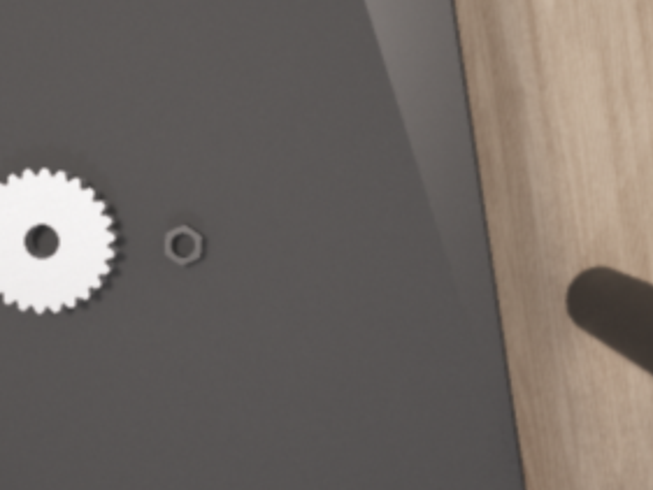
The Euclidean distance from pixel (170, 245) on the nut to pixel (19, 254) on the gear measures 2.1 inches.
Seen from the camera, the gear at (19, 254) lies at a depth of 14 inches.
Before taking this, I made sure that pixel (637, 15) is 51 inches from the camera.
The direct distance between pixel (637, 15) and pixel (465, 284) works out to 40.7 inches.
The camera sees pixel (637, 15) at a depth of 51 inches.
